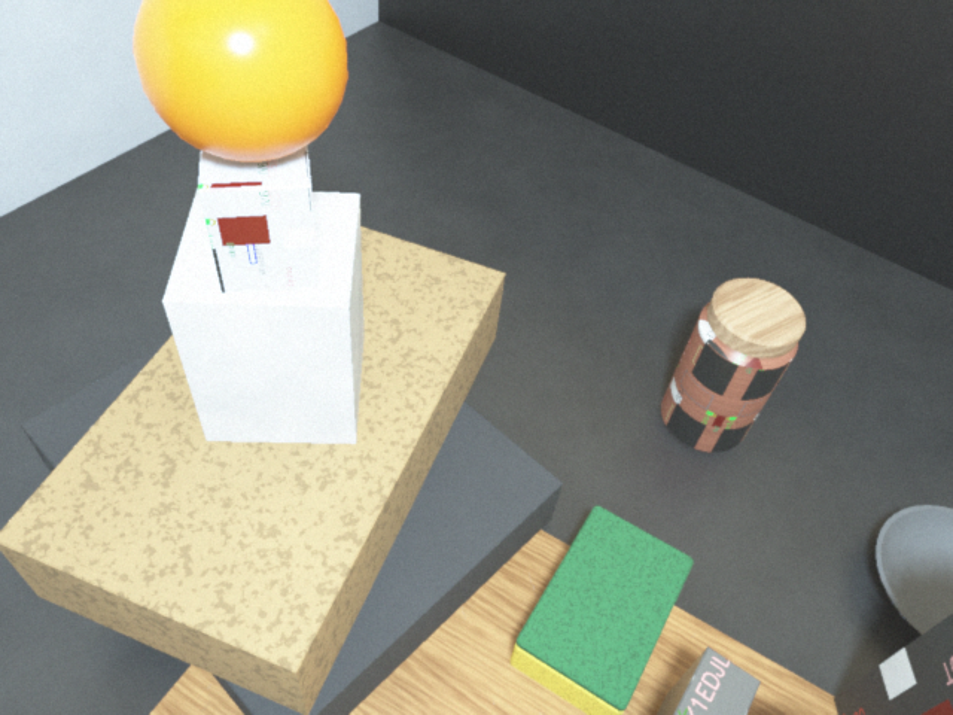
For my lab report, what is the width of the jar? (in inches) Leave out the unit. 2.3
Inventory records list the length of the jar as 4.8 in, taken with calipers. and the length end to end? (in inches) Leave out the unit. 4.8
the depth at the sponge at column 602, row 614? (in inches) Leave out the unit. 16.7
